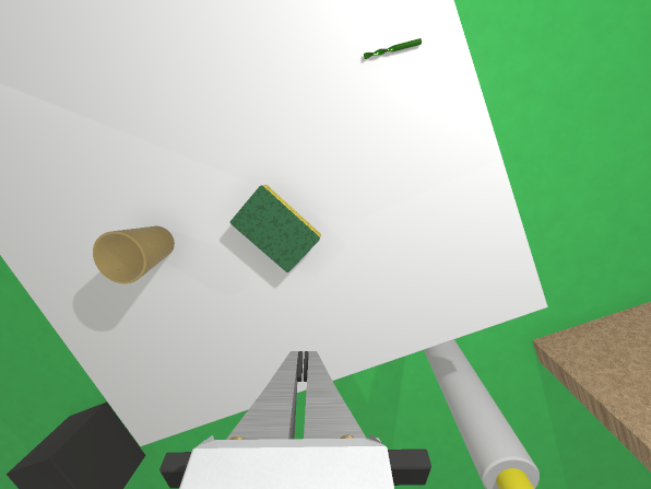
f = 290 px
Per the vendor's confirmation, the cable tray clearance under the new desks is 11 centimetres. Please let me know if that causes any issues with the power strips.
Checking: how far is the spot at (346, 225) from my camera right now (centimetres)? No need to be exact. 41 centimetres, roughly.
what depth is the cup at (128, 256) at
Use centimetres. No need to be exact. The depth is 40 centimetres.
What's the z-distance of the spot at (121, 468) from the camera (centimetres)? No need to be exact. About 149 centimetres from the camera.
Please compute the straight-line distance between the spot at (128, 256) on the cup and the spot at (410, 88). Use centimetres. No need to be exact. roughly 43 centimetres
